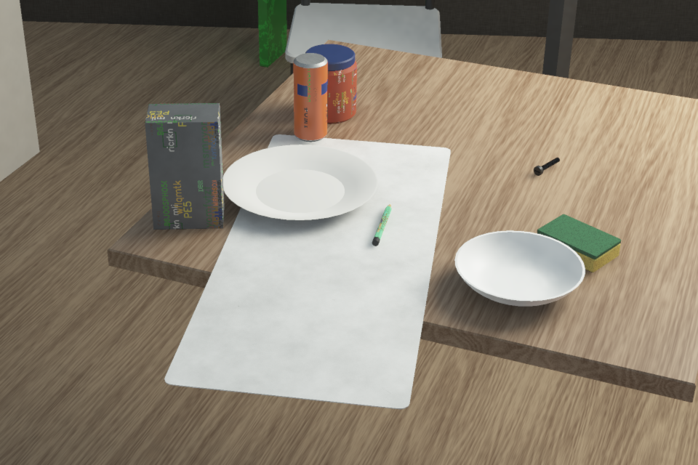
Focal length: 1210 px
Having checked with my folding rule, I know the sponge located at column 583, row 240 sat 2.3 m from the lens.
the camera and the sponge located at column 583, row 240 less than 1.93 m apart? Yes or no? No
